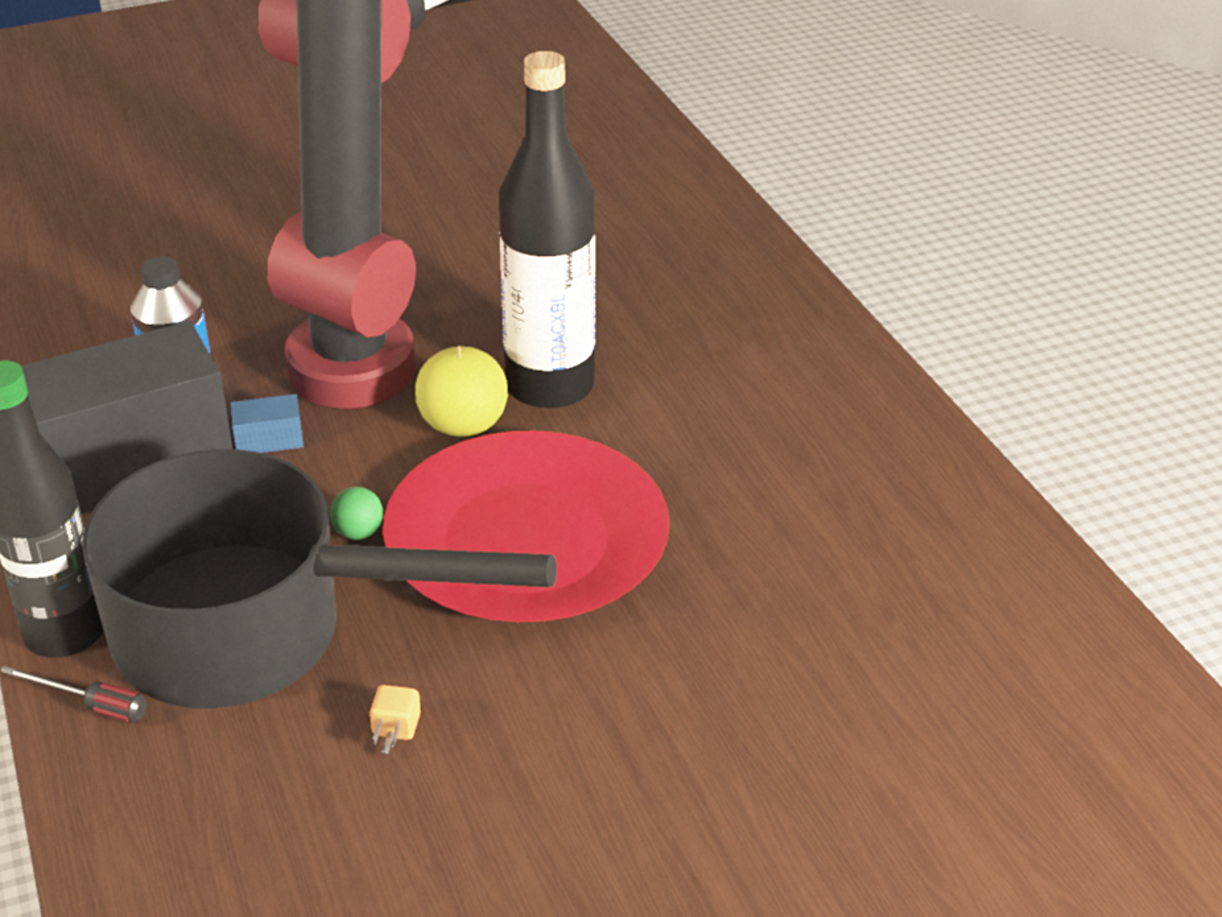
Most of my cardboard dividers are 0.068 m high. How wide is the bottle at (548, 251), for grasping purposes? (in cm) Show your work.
Distance from the camera ≈ 137.5 cm
Edges: (500, 229), (594, 229)
Size in the image = 594 − 500 = 94 px
Focal length ≈ 1750 px
Real size = distance from the camera × size in the image ÷ focal length = 137.5 × 94 ÷ 1750 = 7.4 cm
